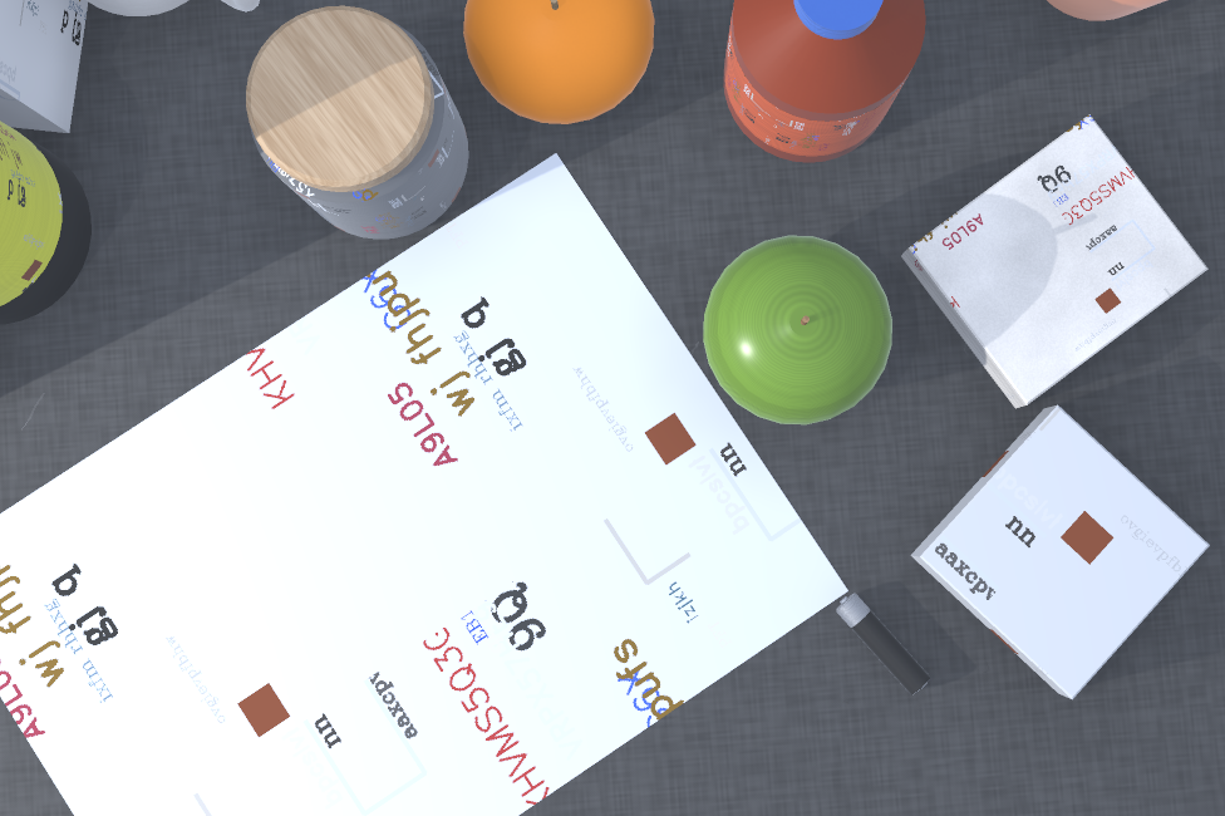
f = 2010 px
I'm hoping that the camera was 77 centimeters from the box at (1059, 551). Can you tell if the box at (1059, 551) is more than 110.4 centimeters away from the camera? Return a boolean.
false
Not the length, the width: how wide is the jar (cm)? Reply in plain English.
For the jar, the width is 6.8 centimeters.
